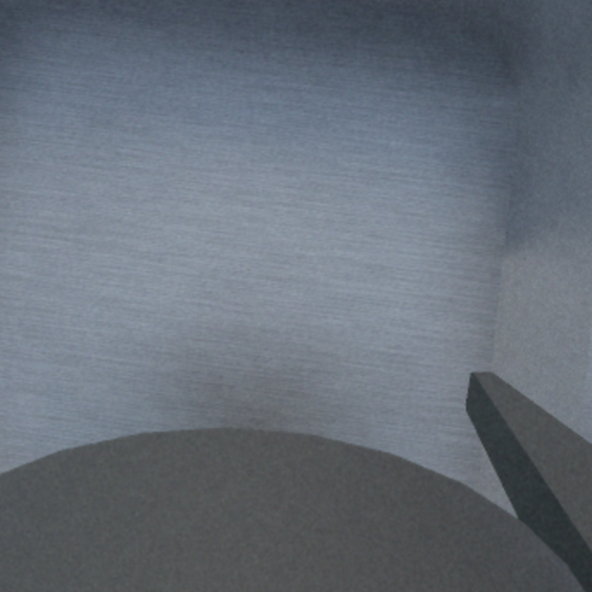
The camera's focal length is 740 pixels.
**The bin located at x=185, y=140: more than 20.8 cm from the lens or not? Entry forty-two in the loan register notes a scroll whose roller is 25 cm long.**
yes

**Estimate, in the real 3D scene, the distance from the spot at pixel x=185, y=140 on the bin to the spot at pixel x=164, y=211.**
Looks like 2.7 cm.

